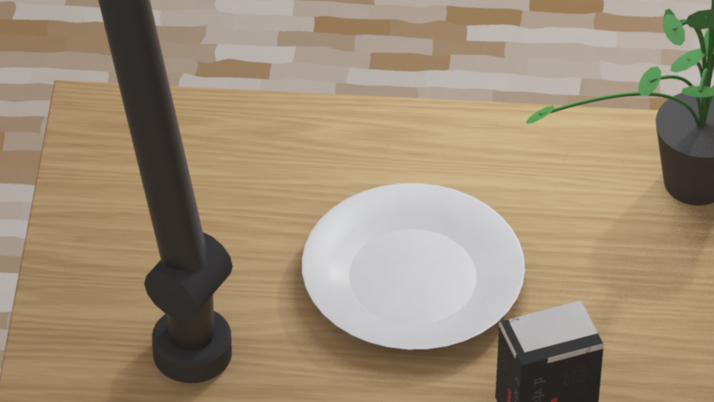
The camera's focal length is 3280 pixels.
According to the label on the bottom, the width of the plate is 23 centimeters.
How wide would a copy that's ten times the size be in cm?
Going by the figure you gave, it's 230 cm.
